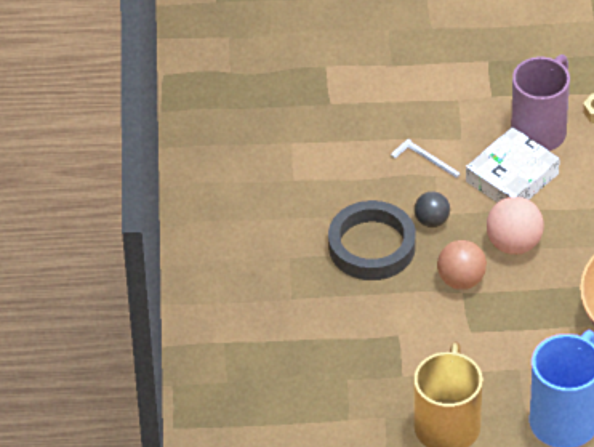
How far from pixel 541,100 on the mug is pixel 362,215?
0.25 m.

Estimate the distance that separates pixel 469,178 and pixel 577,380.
0.34 m.

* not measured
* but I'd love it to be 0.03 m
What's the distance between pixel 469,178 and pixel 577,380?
0.34 m.

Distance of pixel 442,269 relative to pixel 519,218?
0.11 m.

